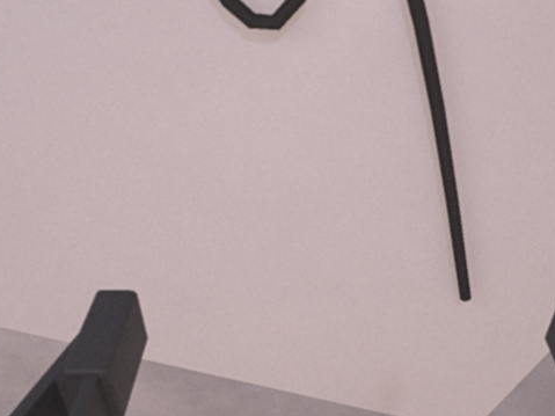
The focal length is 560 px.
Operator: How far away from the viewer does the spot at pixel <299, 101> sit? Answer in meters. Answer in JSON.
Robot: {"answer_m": 0.2}
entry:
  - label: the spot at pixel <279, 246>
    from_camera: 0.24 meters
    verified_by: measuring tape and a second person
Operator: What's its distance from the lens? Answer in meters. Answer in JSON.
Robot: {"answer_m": 0.24}
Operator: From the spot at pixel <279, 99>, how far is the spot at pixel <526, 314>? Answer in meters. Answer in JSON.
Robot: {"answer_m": 0.16}
